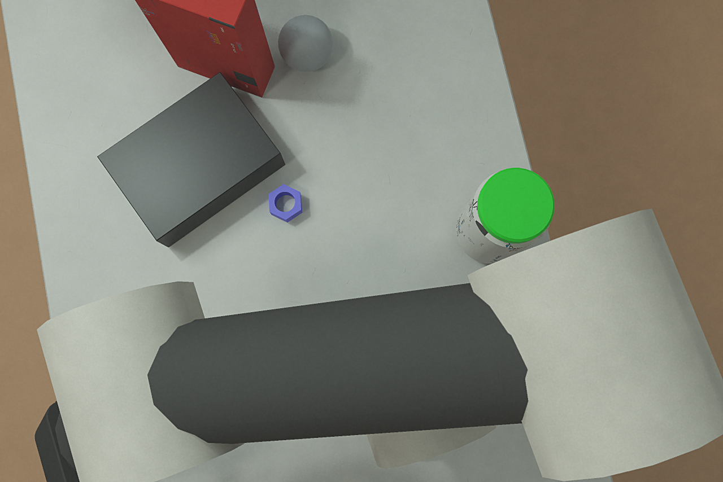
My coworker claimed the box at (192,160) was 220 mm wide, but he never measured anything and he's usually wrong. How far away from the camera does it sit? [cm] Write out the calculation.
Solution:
Real size ≈ 14.7 cm
Edge pixels: (130, 203), (254, 116)
Size in pixels = sqrt((254 - 130)^2 + (203 - 116)^2) = 151 px
Focal length ≈ 740 px
Distance = focal length * real size / size in pixels = 740 * 14.7 / 151 = 72.0 cm
